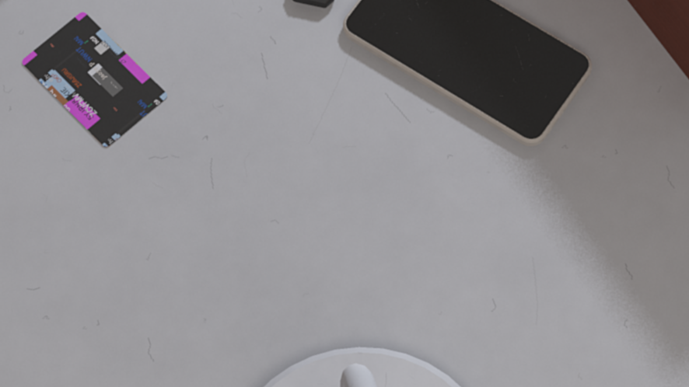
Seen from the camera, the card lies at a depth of 4.2 feet.
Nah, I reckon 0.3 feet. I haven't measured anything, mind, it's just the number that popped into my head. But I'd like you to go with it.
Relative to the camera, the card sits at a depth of 4.2 feet.
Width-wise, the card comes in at 0.2 feet.
